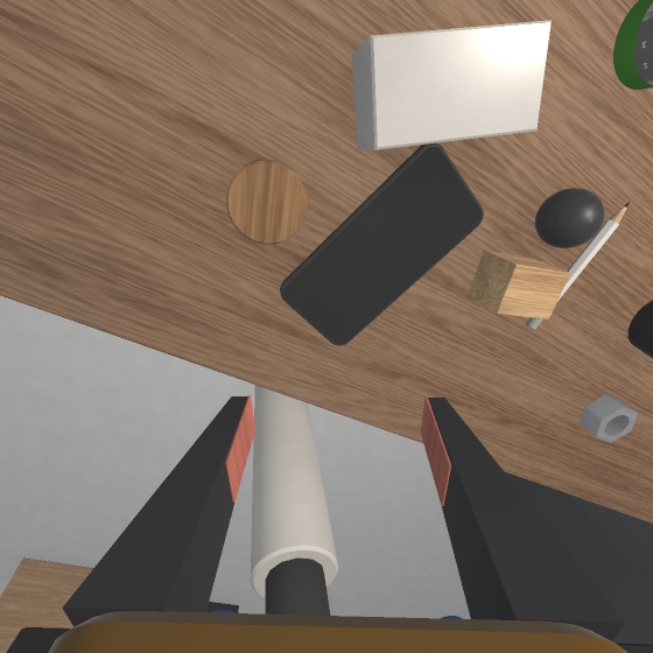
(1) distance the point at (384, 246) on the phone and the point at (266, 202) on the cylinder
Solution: 8.8cm.
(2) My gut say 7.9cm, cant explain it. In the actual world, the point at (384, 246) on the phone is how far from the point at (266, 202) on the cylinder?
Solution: 8.8cm.
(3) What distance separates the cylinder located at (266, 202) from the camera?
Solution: 20.6cm.
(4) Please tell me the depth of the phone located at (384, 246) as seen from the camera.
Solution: 25.1cm.
